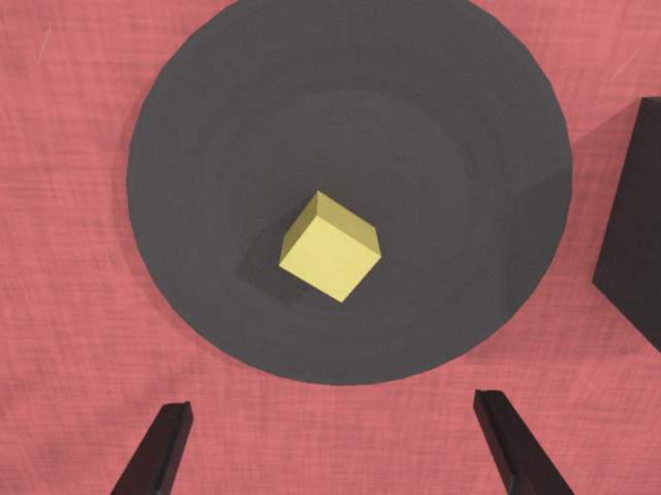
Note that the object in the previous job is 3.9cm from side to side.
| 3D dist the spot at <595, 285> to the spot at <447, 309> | 9.6cm |
